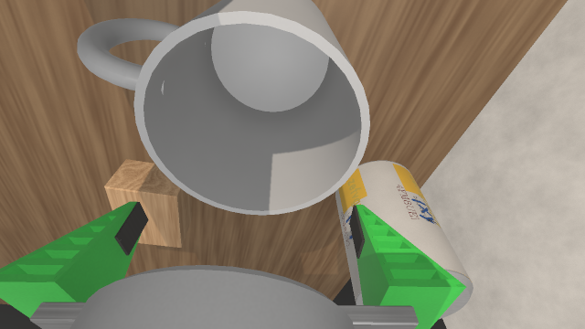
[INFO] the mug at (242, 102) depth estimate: 0.19 m
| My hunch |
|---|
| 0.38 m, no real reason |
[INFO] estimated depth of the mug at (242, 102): 0.19 m
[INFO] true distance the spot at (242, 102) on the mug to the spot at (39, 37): 0.13 m
